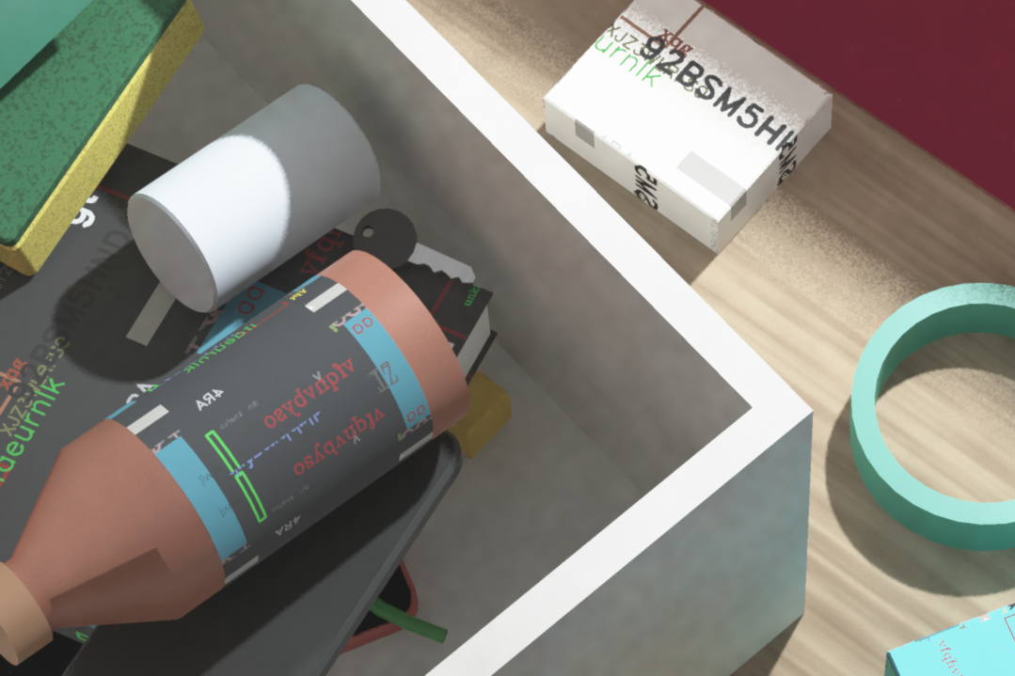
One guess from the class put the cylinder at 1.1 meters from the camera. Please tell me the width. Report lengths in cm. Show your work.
Depth: about 134.0 cm
Edge pixels: (216, 139), (293, 255)
Apparent size = sqrt((293 - 216)^2 + (255 - 139)^2) = 139 px
Focal length: about 4050 px
True size = depth * apparent size / focal length = 134.0 * 139 / 4050 = 4.6 cm
